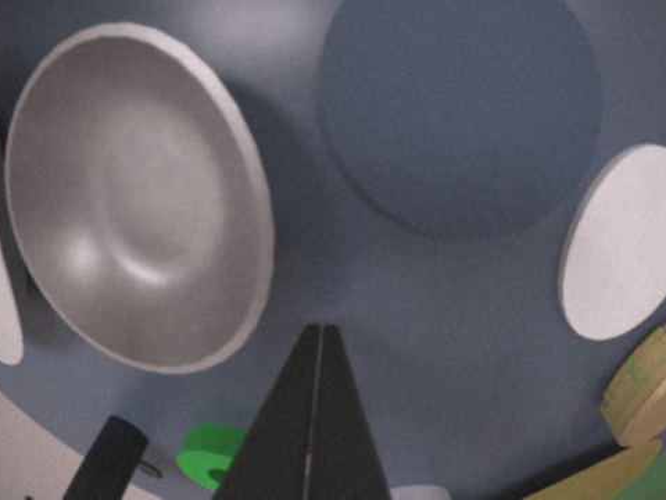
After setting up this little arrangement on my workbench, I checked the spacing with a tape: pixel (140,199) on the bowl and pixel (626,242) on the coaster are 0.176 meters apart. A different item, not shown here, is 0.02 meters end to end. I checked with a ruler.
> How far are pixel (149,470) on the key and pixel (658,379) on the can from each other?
0.358 meters
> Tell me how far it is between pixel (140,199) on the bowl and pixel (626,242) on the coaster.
0.176 meters
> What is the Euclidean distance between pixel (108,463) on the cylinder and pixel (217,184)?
0.192 meters
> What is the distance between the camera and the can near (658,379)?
0.083 meters
